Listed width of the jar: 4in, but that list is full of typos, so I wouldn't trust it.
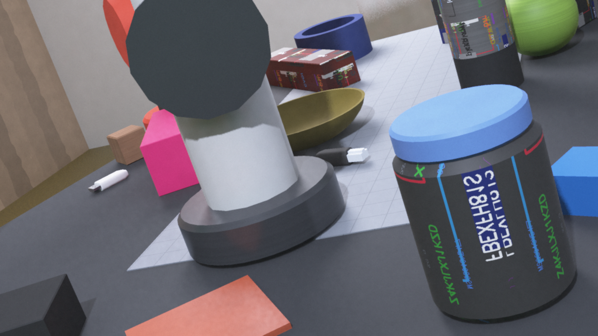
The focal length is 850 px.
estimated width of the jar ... 3in.
